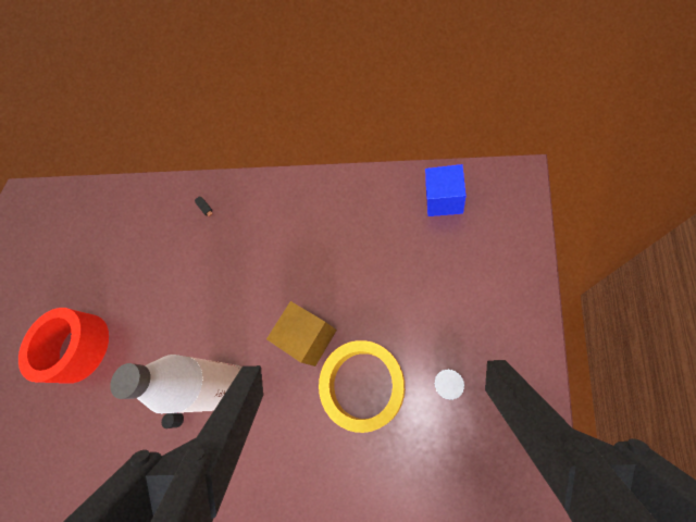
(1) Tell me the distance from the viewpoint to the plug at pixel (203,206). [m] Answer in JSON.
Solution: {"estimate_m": 0.584}
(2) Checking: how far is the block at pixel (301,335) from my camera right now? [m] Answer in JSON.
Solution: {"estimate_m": 0.41}
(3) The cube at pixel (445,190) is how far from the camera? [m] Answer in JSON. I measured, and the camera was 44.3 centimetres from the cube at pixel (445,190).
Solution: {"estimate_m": 0.443}
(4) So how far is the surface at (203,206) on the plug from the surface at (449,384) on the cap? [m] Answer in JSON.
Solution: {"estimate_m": 0.471}
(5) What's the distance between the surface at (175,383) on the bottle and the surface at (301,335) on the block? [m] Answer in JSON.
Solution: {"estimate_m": 0.139}
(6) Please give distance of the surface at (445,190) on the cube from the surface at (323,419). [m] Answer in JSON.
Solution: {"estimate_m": 0.325}
